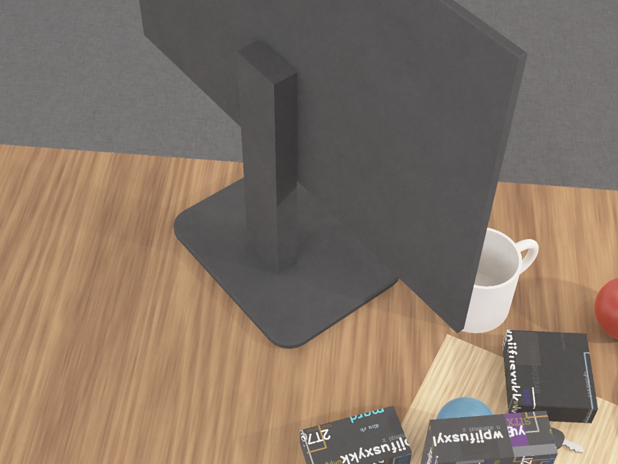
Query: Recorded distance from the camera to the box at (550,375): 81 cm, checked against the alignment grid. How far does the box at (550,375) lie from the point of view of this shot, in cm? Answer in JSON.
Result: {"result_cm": 81}
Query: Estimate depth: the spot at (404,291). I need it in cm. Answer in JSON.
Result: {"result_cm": 89}
